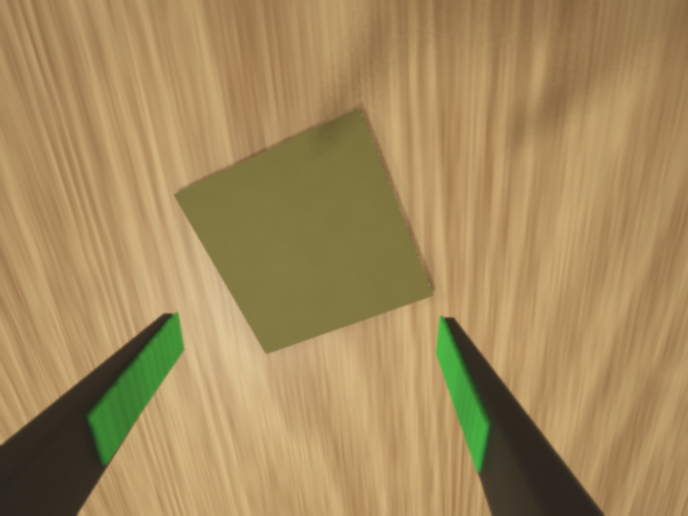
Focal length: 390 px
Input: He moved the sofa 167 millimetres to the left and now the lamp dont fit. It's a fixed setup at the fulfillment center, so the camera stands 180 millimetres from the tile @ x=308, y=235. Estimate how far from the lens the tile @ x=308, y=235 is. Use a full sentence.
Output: The camera sees the tile @ x=308, y=235 at a depth of 180 millimetres.
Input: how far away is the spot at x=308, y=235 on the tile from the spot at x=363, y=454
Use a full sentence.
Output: Going straight from the spot at x=308, y=235 on the tile to the spot at x=363, y=454 covers 139 millimetres.
